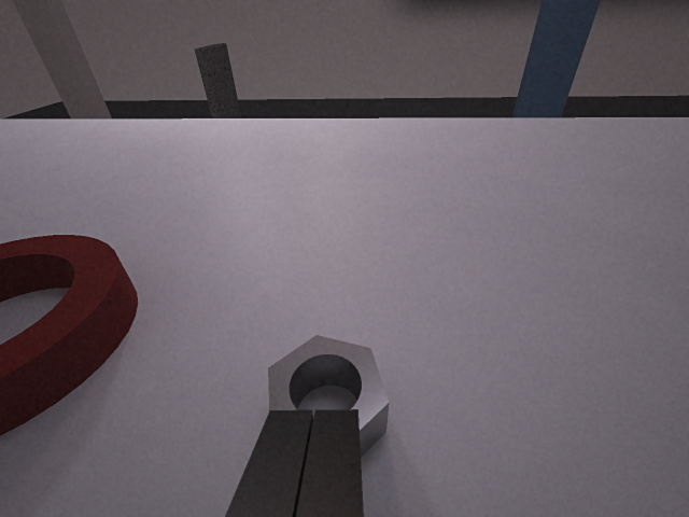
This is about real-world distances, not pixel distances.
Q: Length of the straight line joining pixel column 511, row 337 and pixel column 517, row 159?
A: approx. 233 millimeters
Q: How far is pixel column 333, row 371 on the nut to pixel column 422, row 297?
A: approx. 68 millimeters
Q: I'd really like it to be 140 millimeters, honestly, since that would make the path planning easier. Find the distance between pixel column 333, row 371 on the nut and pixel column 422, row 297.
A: approx. 68 millimeters
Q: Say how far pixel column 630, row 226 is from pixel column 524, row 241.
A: approx. 78 millimeters
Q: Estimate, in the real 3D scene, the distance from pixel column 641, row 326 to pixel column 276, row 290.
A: approx. 179 millimeters
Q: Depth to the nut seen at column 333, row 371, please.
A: approx. 131 millimeters
